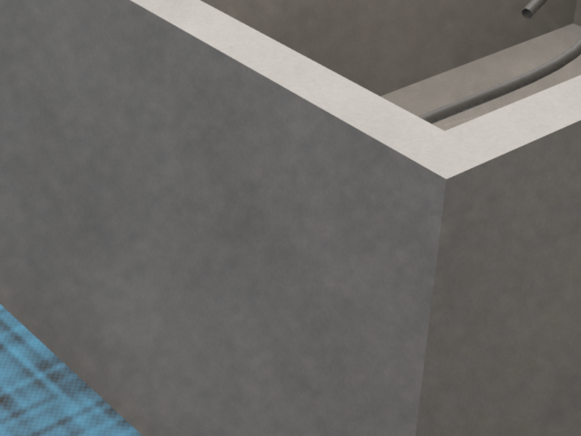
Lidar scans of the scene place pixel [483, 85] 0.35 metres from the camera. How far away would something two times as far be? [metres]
0.7 metres
